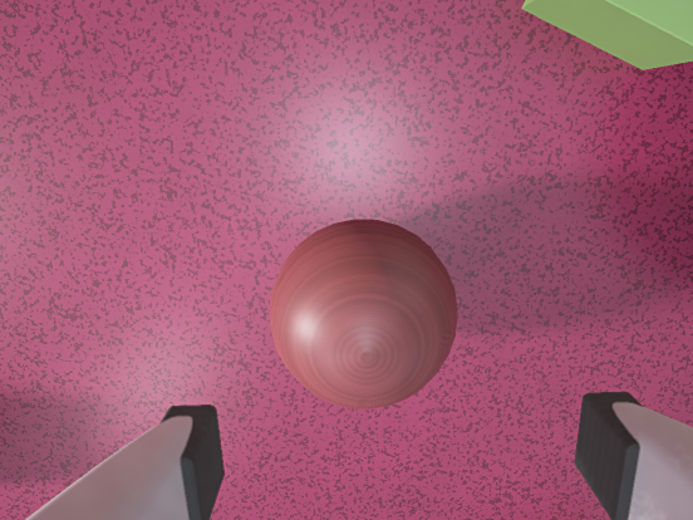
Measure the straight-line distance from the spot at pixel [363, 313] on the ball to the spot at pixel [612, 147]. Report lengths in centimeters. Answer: Just about 12.8 centimetres.
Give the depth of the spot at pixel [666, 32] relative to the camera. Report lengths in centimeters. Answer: It's about 13.4 centimetres away.
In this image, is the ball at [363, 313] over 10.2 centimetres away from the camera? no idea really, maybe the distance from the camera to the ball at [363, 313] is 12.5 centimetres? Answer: yes
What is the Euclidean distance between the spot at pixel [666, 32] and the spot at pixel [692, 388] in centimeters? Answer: About 16.4 centimetres, straight-line.
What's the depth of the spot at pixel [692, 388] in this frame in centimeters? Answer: 21.1 centimetres or so.
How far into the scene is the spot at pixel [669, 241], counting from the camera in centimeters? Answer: About 19 centimetres from the camera.
